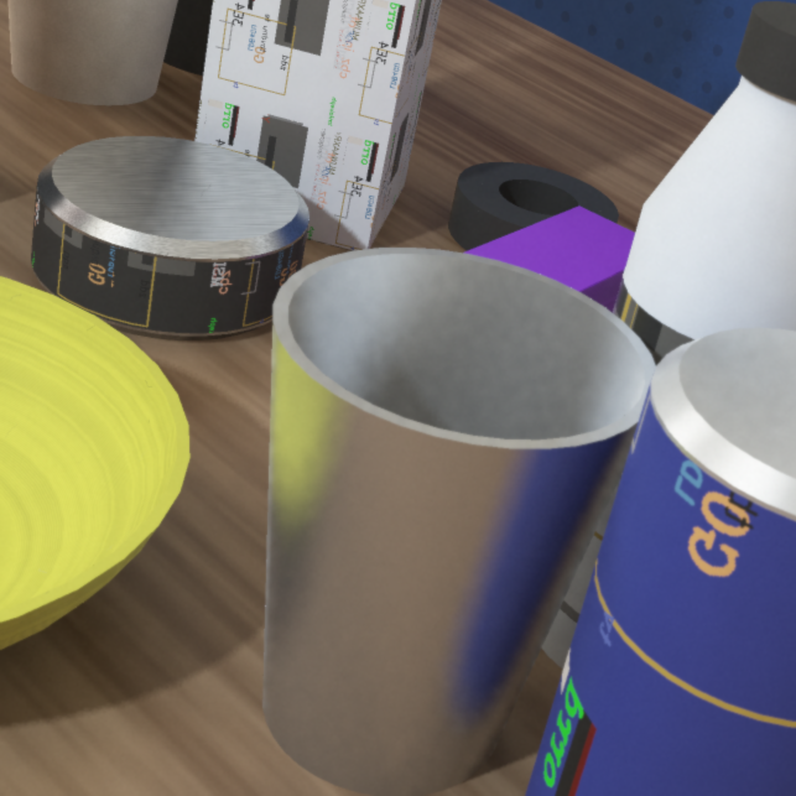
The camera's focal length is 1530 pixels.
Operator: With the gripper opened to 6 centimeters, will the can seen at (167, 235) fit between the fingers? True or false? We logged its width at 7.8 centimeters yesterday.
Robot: false
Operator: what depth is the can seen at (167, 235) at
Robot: about 43.9 centimeters
